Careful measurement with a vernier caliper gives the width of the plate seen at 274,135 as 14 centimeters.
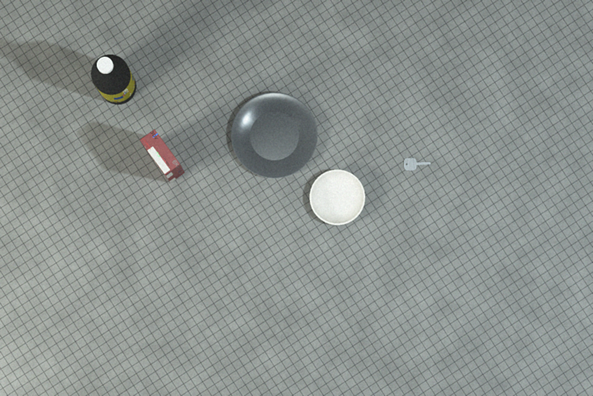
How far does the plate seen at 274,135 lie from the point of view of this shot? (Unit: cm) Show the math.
Actual size ≈ 14.0 cm (given)
Endpoints: (231, 135), (317, 135)
Size in the image = 317 − 231 = 86 px
Focal length ≈ 2020 px
Distance = focal length × actual size ÷ size in the image = 2020 × 14.0 ÷ 86 = 328.8 cm
